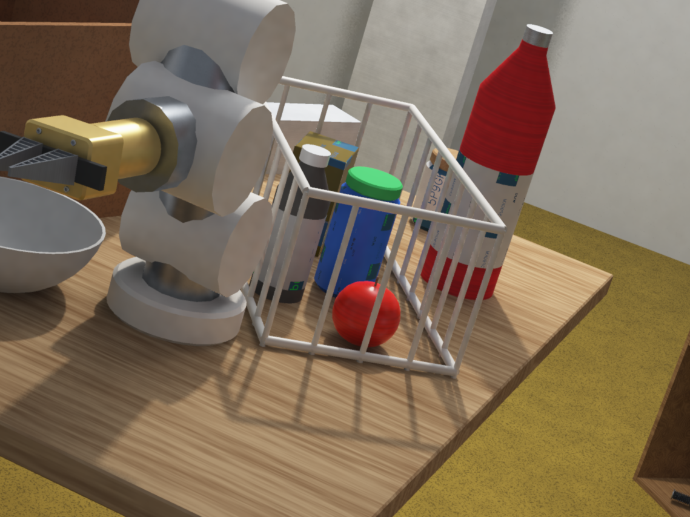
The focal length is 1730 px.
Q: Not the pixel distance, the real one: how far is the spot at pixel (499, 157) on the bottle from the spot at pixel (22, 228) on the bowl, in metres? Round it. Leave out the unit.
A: 0.5
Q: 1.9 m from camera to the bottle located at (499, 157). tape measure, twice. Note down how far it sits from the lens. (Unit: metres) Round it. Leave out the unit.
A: 1.9
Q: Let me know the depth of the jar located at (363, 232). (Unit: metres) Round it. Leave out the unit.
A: 1.8
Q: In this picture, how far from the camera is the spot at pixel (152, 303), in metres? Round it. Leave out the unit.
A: 1.6
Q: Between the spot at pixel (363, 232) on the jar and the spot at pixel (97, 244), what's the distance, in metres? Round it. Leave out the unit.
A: 0.3
